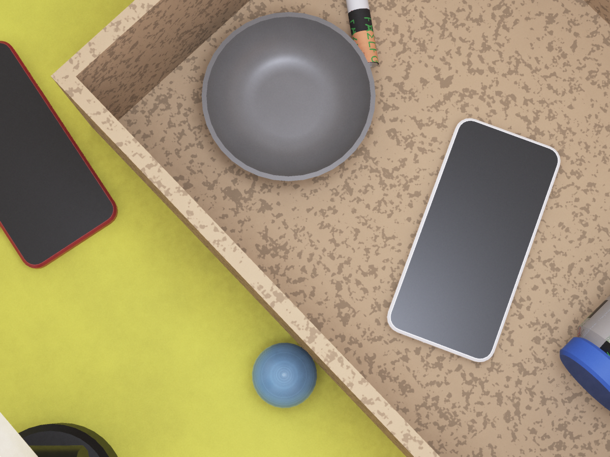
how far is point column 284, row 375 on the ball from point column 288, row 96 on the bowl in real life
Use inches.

7.2 inches

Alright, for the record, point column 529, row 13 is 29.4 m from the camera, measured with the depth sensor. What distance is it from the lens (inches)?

I think there's been a mix-up: it looks like 29.4 inches, not 29.4 m.

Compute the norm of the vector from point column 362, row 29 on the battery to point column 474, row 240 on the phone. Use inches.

6 inches

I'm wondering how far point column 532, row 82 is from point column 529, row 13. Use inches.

1.8 inches

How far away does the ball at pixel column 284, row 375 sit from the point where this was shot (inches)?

26.6 inches

